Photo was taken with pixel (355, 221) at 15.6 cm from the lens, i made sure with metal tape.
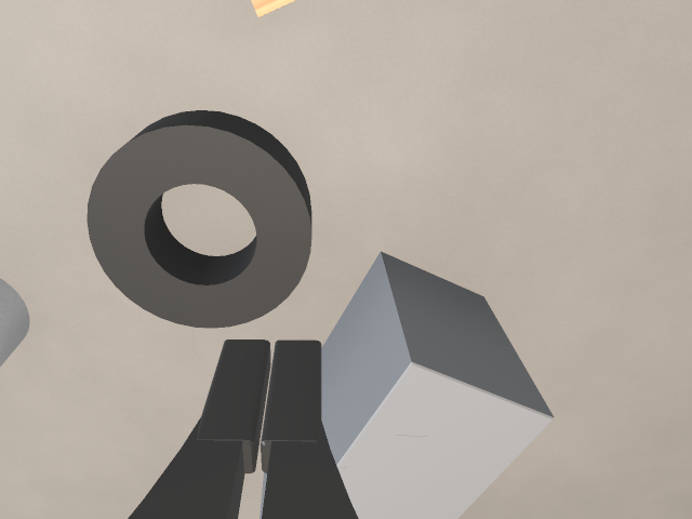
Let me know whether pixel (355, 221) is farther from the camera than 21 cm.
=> nope
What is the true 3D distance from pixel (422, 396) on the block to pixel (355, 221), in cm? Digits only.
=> 6
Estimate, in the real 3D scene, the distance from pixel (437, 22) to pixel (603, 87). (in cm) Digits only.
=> 5
